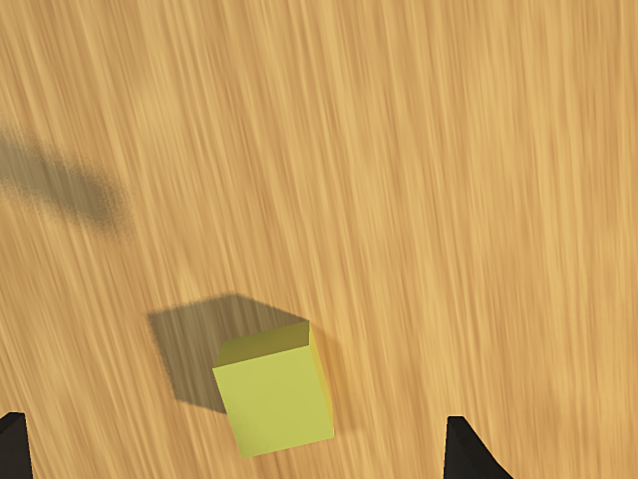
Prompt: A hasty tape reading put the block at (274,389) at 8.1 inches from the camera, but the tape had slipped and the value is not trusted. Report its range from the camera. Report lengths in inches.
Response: 7.3 inches

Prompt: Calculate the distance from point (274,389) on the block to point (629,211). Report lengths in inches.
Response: 6.8 inches

